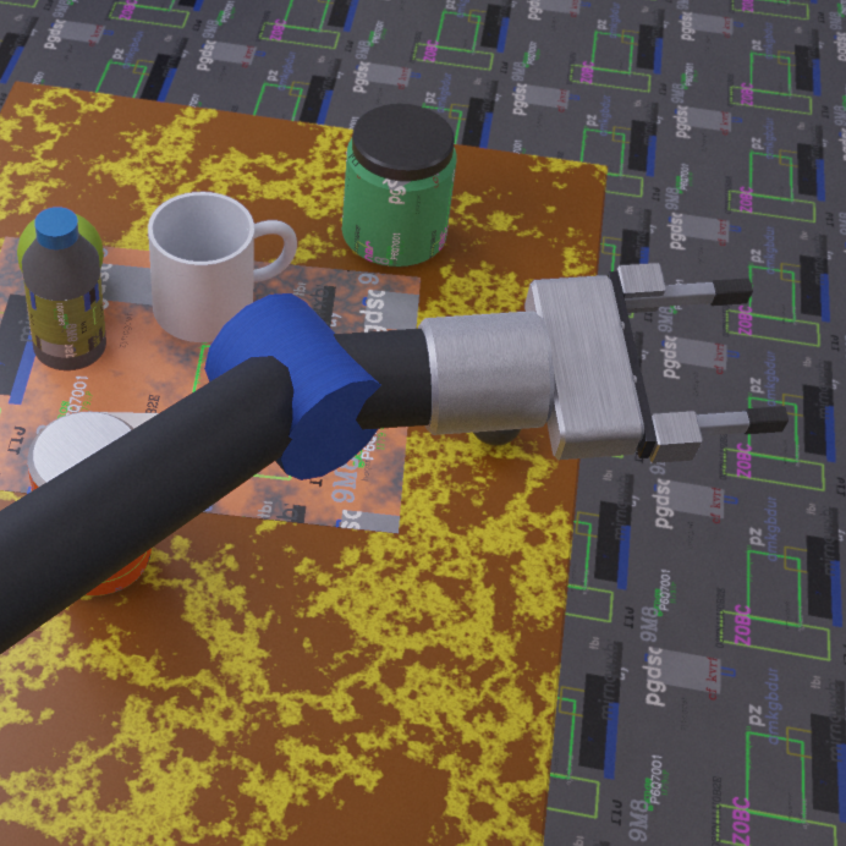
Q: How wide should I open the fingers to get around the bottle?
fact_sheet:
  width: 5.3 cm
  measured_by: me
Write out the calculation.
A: Actual size = 5.3 cm (your figure)
Answer: 5.3 cm
